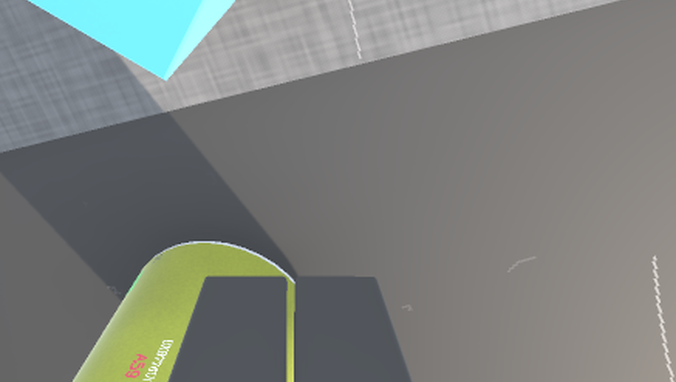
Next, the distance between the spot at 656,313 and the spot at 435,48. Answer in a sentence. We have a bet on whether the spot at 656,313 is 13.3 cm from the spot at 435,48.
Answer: As the crow flies, the spot at 656,313 to the spot at 435,48 is 8.7 cm.
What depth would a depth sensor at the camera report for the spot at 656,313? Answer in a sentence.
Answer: The z-distance from the camera to the spot at 656,313 is 21.2 cm.
